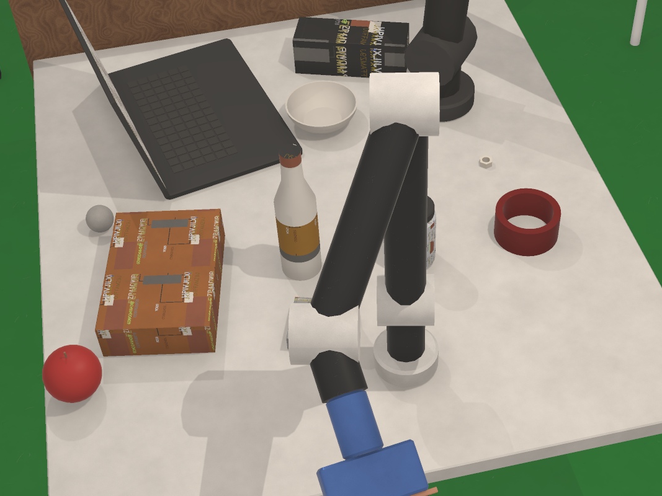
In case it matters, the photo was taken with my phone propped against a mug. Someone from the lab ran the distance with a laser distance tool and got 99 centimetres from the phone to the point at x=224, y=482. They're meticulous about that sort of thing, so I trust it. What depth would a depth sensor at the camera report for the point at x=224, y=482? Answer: 99 centimetres
